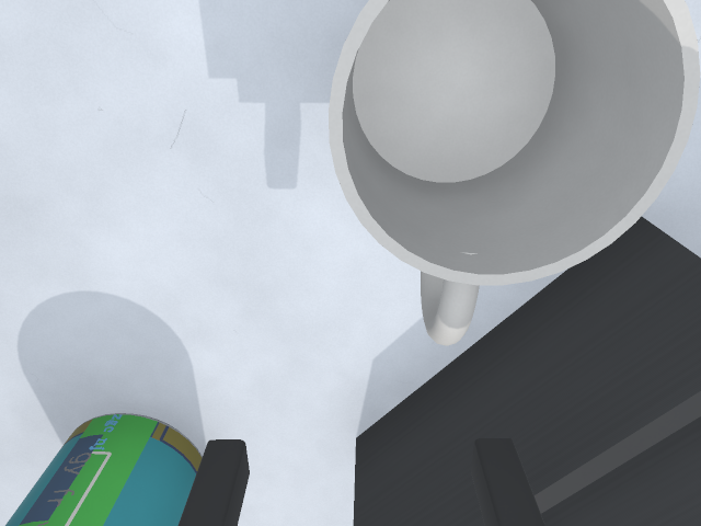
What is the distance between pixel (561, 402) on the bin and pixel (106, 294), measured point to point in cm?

19 centimetres

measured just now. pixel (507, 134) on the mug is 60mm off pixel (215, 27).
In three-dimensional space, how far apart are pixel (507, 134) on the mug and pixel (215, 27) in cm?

6 centimetres

